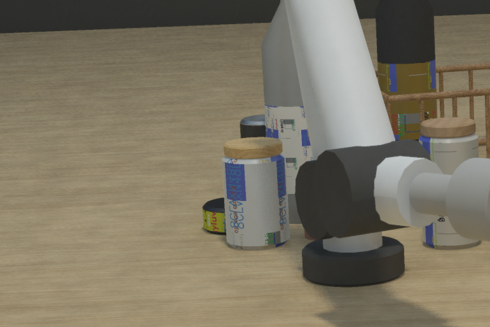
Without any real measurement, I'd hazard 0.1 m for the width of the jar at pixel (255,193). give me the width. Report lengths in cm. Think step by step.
Depth ≈ 220.9 cm
Endpoints: (223, 195), (286, 191)
Size in pixels = √((286 - 223)² + (195 - 191)²) = 63 px
Focal length ≈ 1790 px
Actual size = depth · size in pixels / focal length = 220.9 · 63 / 1790 = 7.8 cm
